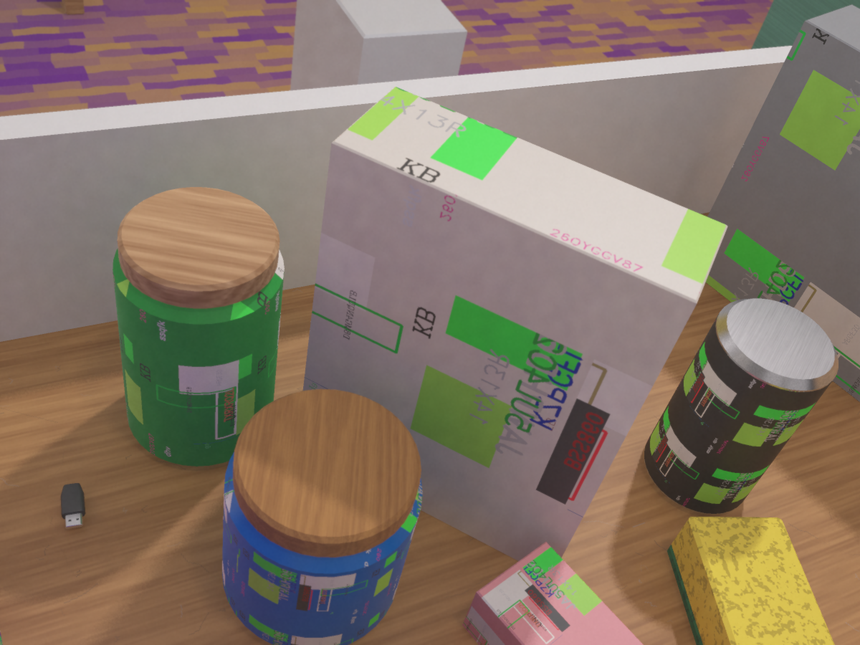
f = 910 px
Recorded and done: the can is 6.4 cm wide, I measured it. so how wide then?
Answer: 6.4 cm
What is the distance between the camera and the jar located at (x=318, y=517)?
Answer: 37.4 cm
